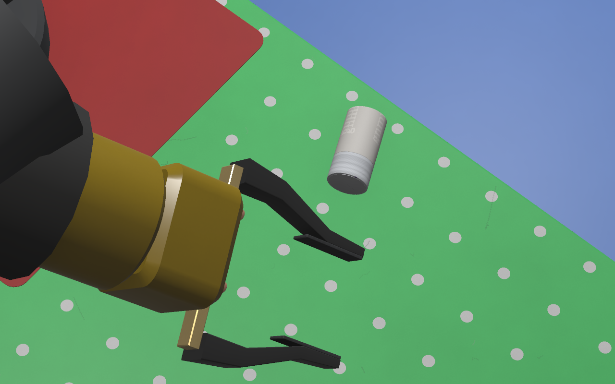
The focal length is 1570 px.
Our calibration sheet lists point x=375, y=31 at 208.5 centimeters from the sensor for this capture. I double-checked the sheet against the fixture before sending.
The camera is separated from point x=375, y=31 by 208.5 centimeters.
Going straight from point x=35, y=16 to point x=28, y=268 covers 38.3 centimeters.
